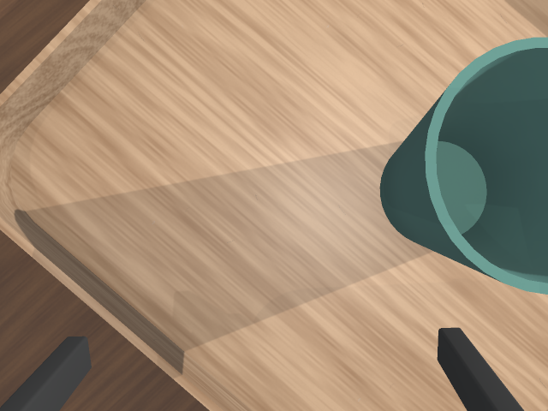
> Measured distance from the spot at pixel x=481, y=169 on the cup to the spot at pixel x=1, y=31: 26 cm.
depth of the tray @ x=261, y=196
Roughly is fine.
23 cm
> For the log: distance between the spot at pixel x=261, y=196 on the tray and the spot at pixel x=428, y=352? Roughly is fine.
12 cm
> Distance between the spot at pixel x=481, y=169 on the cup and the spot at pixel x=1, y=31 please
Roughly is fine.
26 cm
